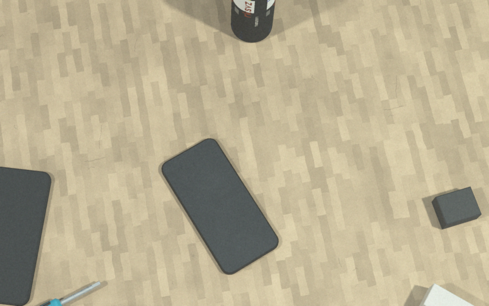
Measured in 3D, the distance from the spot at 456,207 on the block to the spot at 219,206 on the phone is 279 millimetres.
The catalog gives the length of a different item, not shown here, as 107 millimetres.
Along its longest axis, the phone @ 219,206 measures 159 millimetres.
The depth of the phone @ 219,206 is 1107 millimetres.
